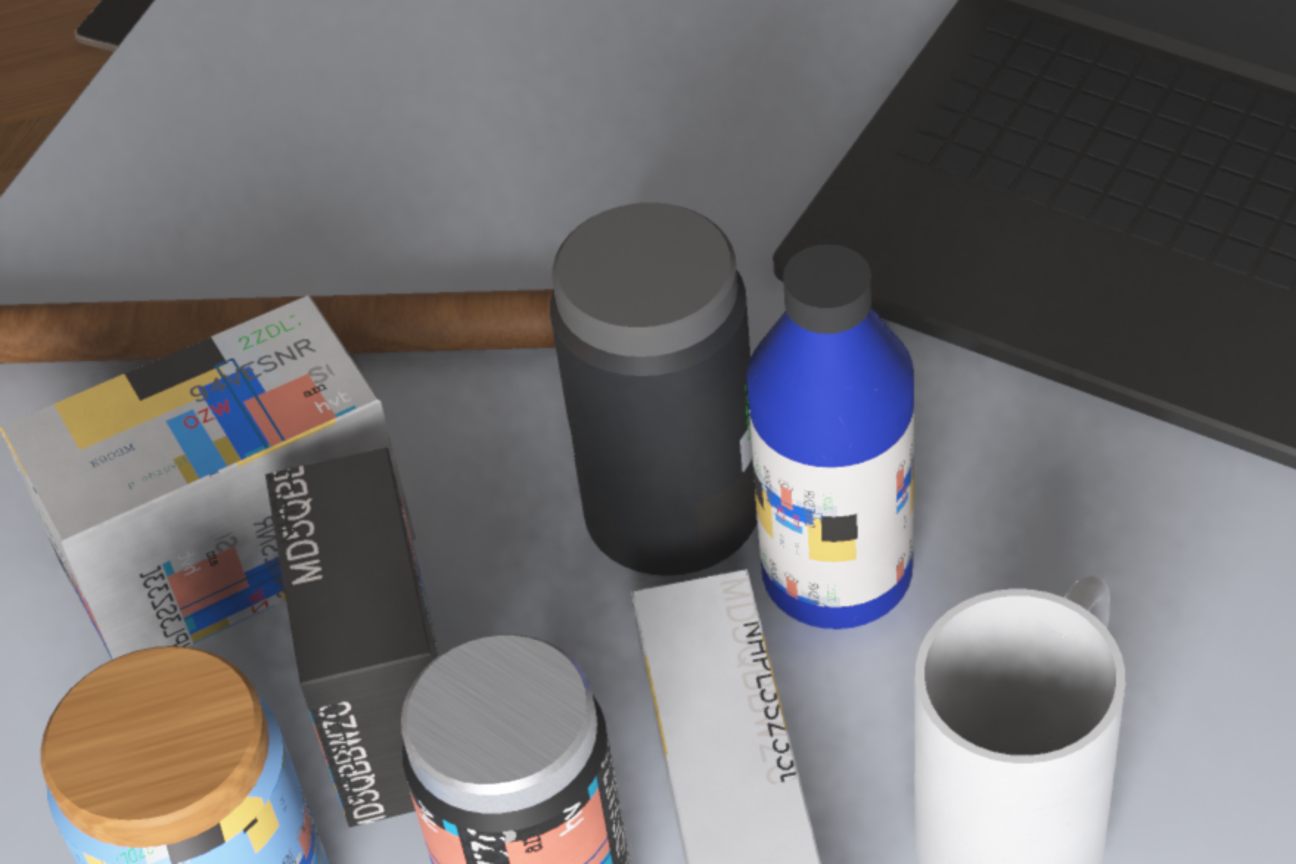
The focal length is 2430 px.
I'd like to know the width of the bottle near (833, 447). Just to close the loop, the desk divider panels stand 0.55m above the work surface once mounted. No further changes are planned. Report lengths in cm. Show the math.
Distance ≈ 87.0 cm
Endpoints: (751, 437), (913, 437)
Apparent size = 913 - 751 = 162 px
Physical size = distance × apparent size / focal length = 87.0 × 162 / 2430 = 5.8 cm
